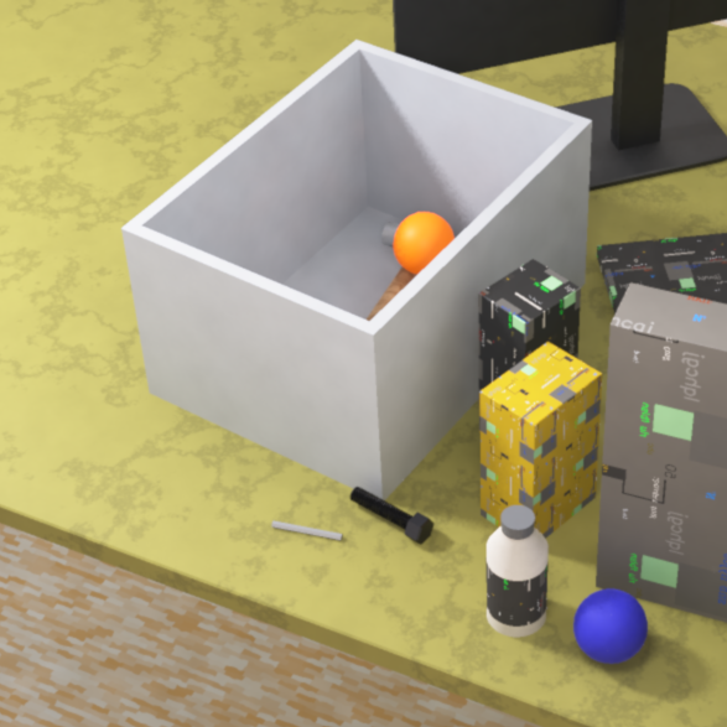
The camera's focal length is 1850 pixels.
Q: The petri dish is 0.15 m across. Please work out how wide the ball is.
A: 0.06 m
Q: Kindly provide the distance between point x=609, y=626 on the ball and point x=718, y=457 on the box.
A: 0.18 m
